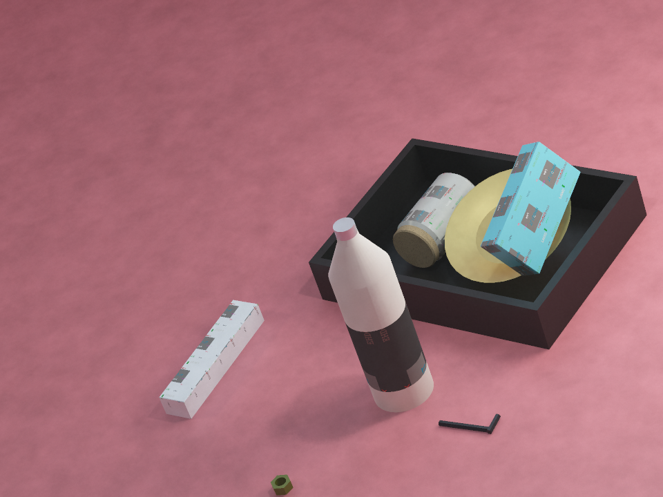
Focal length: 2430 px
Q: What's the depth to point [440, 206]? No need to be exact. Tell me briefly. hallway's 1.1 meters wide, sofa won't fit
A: 3.6 meters from the camera.
